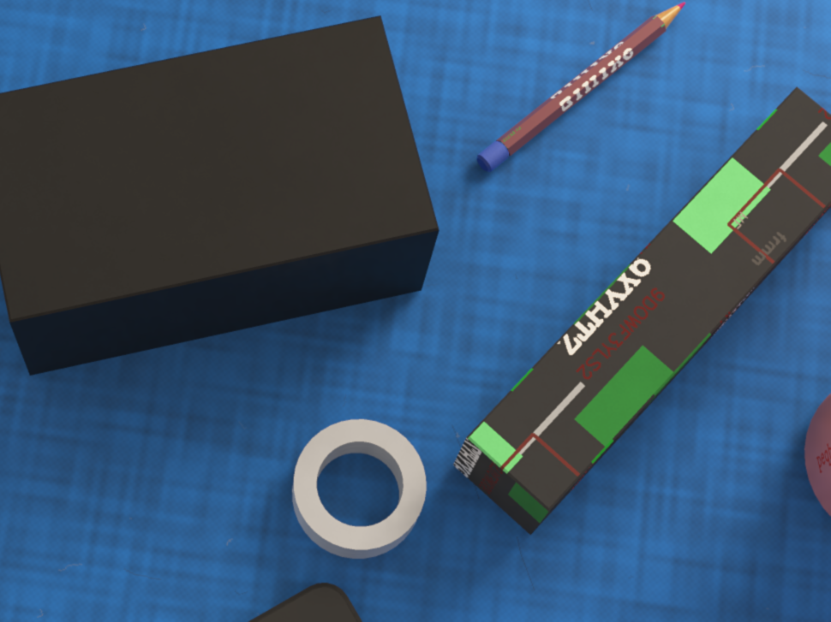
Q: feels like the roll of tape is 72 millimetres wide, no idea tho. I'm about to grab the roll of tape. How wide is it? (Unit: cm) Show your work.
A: Distance ~ 72.8 cm
Endpoints: (298, 459), (417, 518)
Apparent span = sqrt((417 - 298)**2 + (518 - 459)**2) = 133 px
Focal length ~ 1980 px
True span = distance * apparent span / focal length = 72.8 * 133 / 1980 = 4.9 cm
